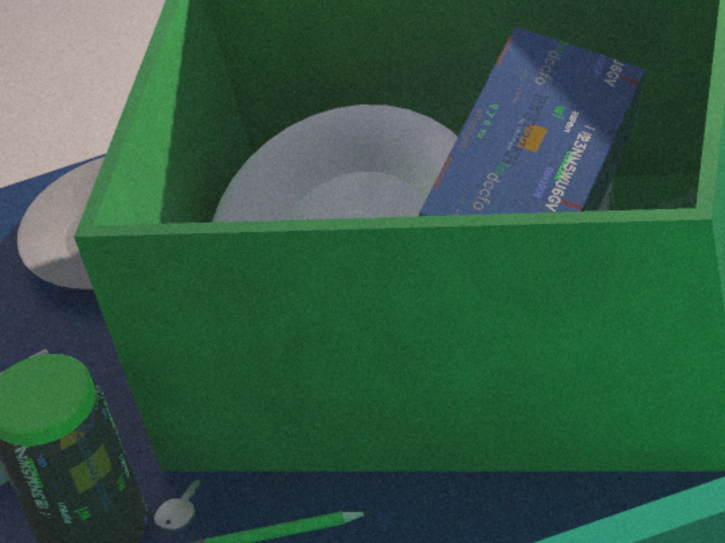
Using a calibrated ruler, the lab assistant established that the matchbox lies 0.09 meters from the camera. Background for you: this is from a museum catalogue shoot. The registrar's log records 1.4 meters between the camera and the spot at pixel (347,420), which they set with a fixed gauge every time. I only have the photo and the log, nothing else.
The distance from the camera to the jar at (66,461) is 1.35 meters.
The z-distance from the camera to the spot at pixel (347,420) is 1.4 meters.
